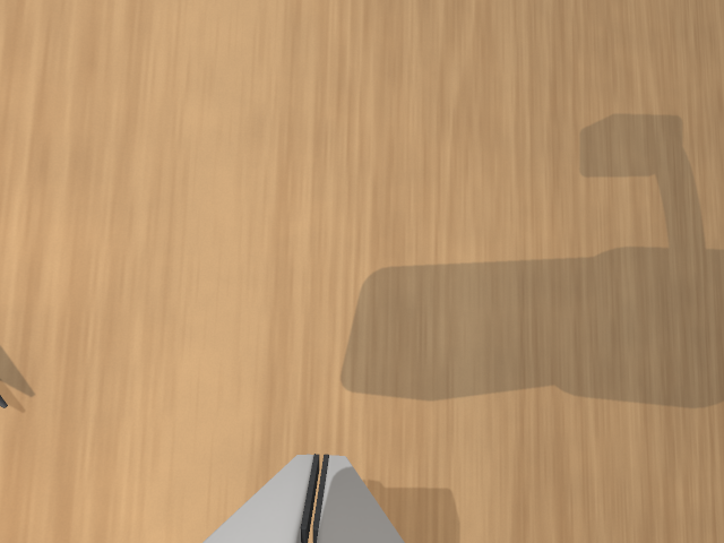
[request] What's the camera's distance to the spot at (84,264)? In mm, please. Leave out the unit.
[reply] 162
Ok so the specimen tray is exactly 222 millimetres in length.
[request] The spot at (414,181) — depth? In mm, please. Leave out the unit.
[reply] 207
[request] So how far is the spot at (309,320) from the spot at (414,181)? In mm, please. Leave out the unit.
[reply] 96
